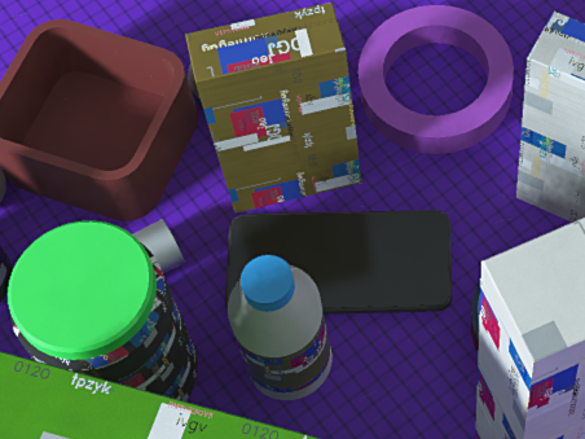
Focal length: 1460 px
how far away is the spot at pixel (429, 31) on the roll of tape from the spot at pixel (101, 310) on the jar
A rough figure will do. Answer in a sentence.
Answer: A straight line from the spot at pixel (101, 310) on the jar to the spot at pixel (429, 31) on the roll of tape would be 35 centimeters long.
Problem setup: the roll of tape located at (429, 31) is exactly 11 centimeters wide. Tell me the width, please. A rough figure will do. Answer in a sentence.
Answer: Measured across, the roll of tape located at (429, 31) comes to 11 centimeters.
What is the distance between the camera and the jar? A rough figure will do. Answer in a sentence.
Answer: Seen from the camera, the jar lies at a depth of 82 centimeters.
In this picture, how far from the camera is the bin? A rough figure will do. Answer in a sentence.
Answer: The bin is at a depth of 104 centimeters.
